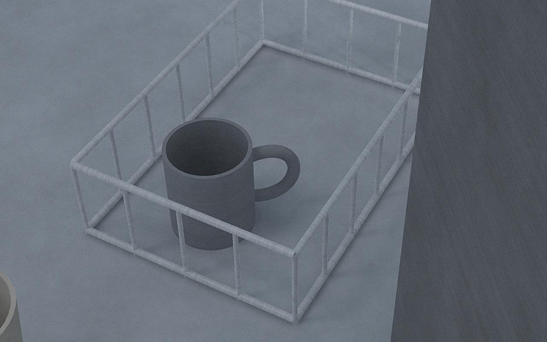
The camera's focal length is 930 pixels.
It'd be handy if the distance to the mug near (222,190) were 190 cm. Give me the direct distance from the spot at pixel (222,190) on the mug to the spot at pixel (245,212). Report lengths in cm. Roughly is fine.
4
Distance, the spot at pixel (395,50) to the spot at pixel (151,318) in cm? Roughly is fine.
33
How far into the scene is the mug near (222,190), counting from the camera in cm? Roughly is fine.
67
